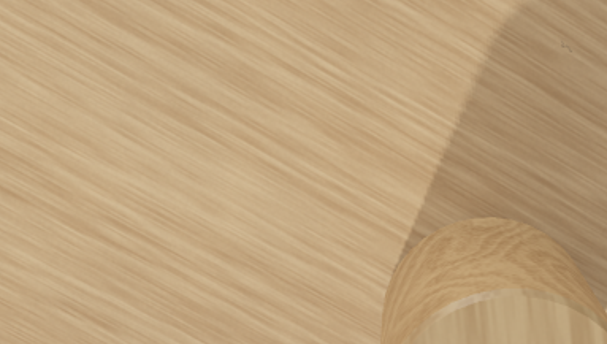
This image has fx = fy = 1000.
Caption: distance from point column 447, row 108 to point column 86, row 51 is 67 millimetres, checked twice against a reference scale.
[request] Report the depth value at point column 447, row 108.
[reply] 184 millimetres
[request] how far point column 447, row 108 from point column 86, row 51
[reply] 67 millimetres
